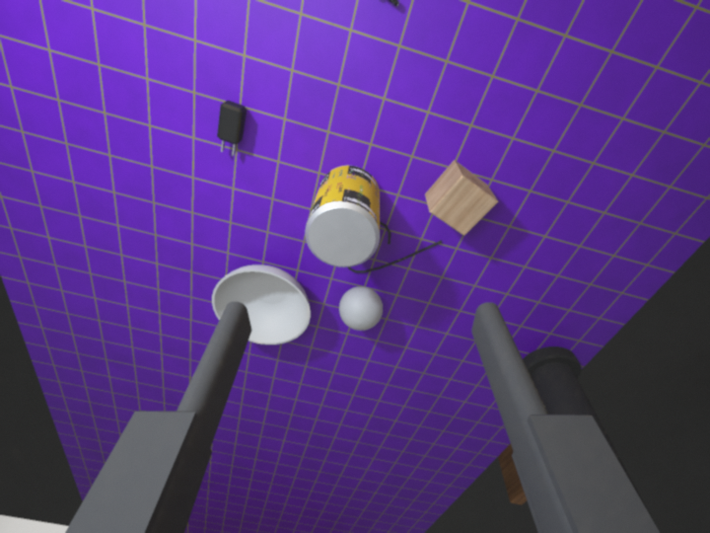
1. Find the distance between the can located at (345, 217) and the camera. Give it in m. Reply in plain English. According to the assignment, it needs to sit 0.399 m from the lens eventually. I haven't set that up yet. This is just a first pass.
It's 0.345 m away.
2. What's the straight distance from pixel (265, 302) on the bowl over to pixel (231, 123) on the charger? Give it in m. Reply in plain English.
Looks like 0.262 m.
